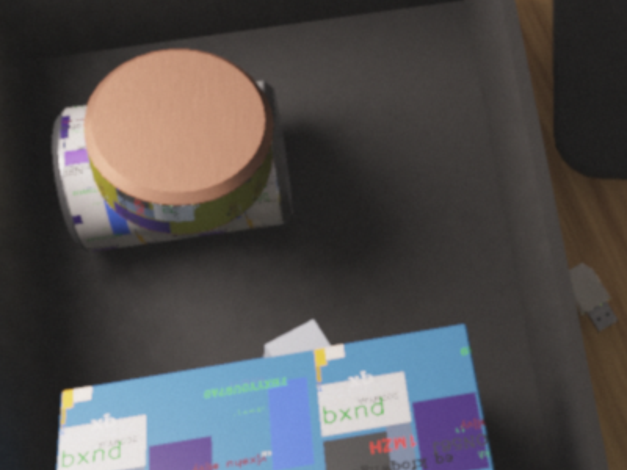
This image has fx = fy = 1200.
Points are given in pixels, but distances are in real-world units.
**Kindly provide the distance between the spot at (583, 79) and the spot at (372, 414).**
Approximately 261mm.

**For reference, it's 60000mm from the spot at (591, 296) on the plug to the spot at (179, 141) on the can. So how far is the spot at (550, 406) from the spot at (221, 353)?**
Close to 174mm.

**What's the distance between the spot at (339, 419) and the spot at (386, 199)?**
185mm or so.

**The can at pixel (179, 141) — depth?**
Looks like 541mm.

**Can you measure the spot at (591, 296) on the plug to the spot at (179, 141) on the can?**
That 60000mm doesn't fit this picture. I'd estimate 234mm.

